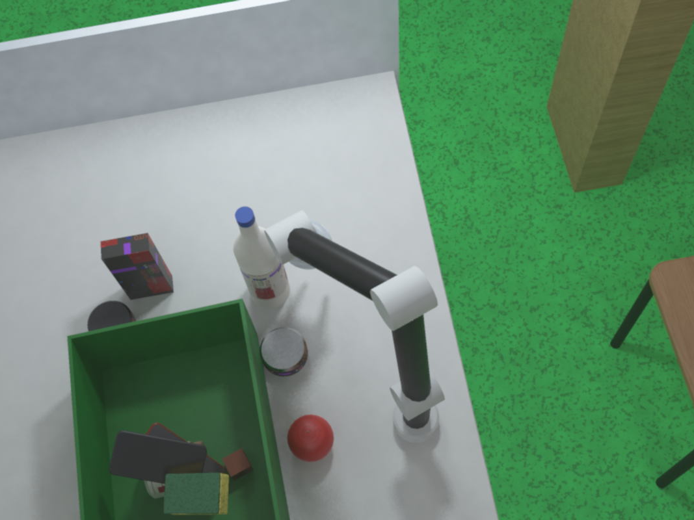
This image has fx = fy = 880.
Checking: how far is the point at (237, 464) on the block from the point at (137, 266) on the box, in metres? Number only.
0.39
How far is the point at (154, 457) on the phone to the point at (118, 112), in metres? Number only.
0.78
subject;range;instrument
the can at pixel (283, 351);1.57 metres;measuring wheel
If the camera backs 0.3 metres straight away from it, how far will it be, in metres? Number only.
1.87
